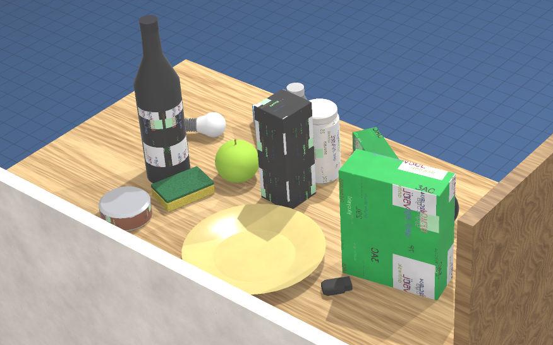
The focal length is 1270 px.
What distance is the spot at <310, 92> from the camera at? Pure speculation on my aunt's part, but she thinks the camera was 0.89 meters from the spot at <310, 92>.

It's about 3.56 meters away.

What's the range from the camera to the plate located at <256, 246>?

Maybe 2.01 meters.

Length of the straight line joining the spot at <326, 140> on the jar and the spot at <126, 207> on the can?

roughly 0.35 meters

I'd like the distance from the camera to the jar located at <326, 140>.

The jar located at <326, 140> sits about 2.09 meters away.

